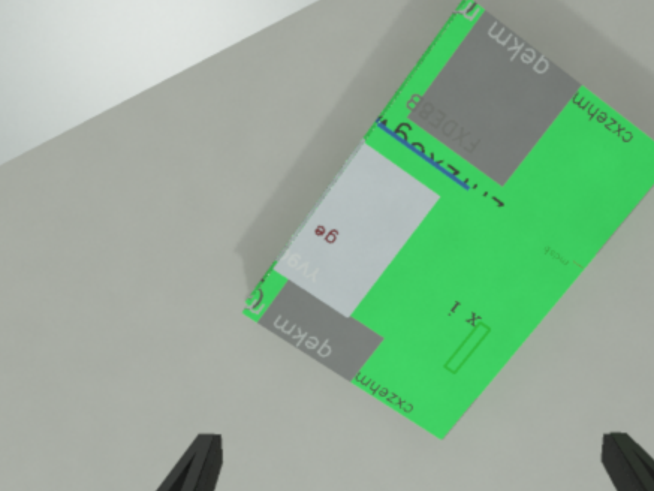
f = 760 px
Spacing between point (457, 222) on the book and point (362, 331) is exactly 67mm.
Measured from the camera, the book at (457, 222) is 337mm away.
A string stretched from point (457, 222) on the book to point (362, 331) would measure 67mm.
